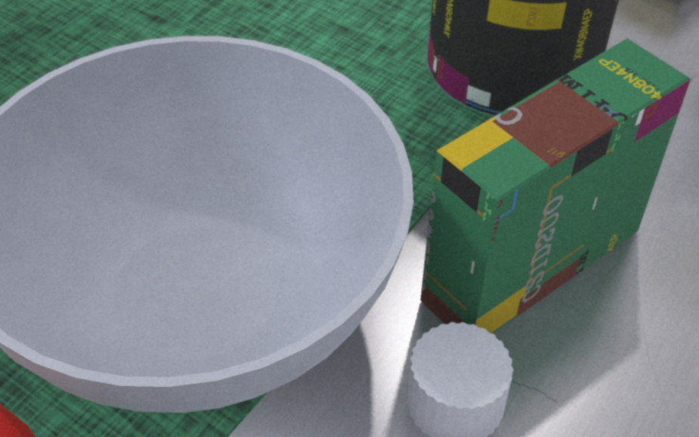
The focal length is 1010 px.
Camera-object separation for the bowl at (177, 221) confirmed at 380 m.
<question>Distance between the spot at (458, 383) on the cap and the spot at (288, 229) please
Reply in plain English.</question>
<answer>They're about 93 millimeters apart.</answer>
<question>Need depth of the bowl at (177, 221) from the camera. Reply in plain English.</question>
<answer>That 380 m doesn't fit this picture. I'd estimate 380 millimeters.</answer>
